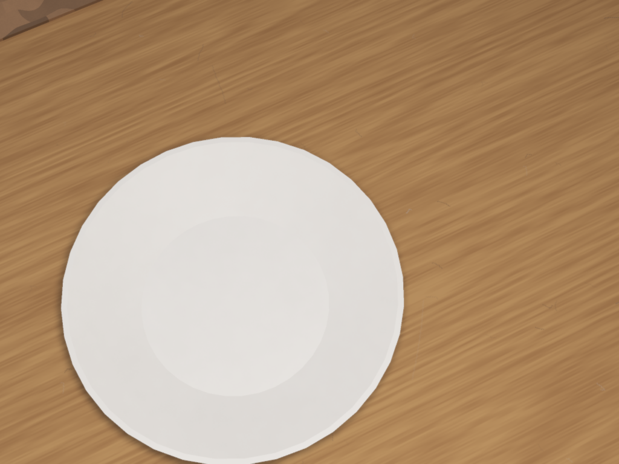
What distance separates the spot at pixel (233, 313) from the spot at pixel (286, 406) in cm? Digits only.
5.9
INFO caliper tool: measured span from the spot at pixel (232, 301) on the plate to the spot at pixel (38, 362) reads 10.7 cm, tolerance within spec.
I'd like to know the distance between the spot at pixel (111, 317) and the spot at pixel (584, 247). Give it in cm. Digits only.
25.8
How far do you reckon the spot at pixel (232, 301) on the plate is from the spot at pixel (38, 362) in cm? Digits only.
10.7
